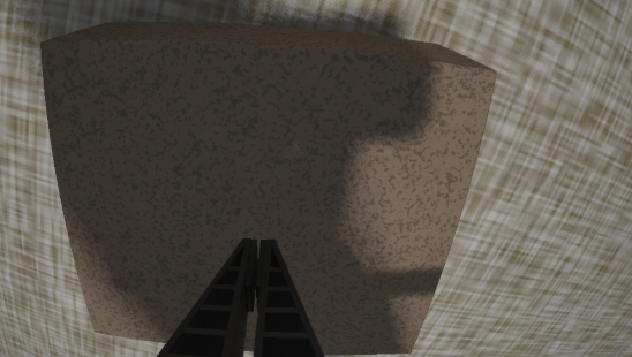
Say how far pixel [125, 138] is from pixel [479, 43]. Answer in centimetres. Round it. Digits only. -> 15
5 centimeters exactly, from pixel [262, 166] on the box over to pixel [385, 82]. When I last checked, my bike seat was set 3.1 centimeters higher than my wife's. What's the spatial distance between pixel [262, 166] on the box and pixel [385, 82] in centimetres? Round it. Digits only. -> 5
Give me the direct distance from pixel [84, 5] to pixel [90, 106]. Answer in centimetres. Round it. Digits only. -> 8
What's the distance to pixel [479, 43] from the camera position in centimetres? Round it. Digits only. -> 19
